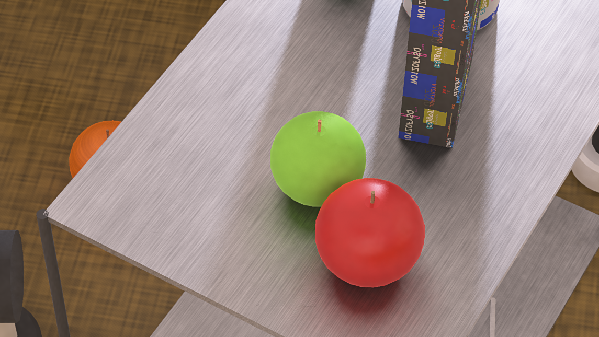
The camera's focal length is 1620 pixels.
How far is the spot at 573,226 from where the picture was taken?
148.1 cm

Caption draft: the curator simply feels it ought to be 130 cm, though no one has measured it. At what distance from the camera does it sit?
148.1 cm

